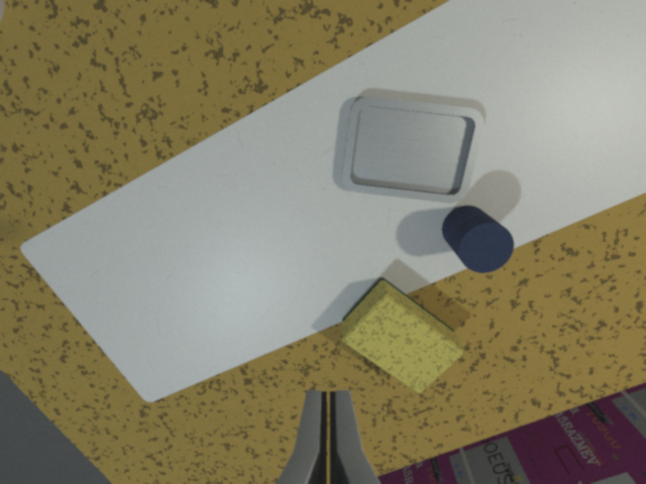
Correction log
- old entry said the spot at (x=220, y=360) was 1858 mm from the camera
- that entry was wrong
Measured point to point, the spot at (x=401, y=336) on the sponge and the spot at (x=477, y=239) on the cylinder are 116 mm apart.
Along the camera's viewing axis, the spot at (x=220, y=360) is 424 mm out.
